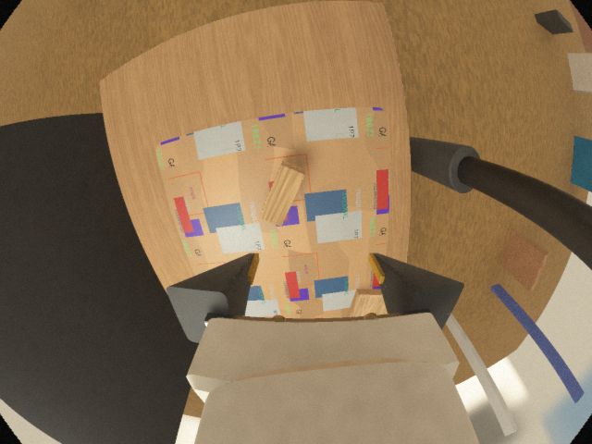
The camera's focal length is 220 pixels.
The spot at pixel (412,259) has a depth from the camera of 52.4 inches.
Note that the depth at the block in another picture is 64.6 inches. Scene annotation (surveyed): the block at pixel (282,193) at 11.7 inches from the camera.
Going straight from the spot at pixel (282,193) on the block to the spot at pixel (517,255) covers 84.8 inches.
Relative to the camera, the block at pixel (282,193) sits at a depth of 11.7 inches.
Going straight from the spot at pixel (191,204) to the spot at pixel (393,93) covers 14.9 inches.
